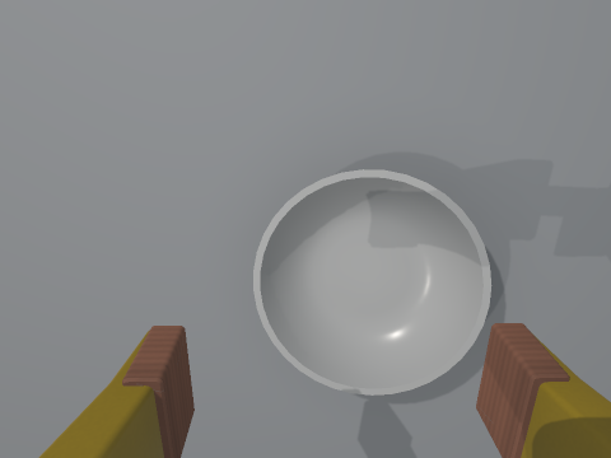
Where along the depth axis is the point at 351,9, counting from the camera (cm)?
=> Roughly 17.6 cm
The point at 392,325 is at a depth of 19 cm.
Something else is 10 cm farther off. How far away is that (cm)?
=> 29 cm
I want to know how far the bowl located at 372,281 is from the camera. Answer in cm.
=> Roughly 18.8 cm
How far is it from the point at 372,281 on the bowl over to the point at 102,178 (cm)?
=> Roughly 13.6 cm
